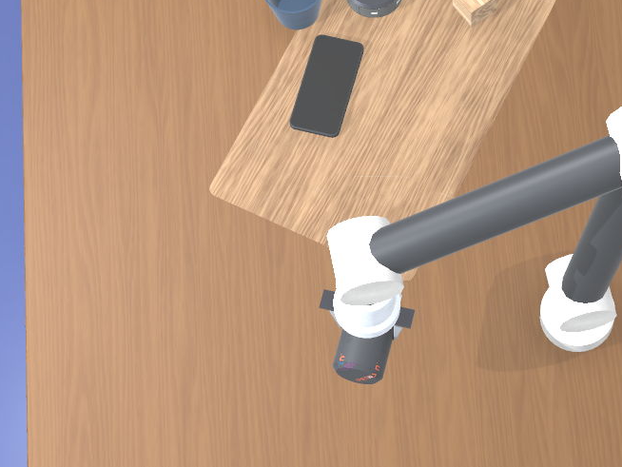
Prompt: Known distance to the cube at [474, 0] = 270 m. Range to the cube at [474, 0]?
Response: I think there's been a mix-up: it looks like 266 centimeters, not 270 m.

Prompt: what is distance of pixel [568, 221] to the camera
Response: approximately 257 centimeters

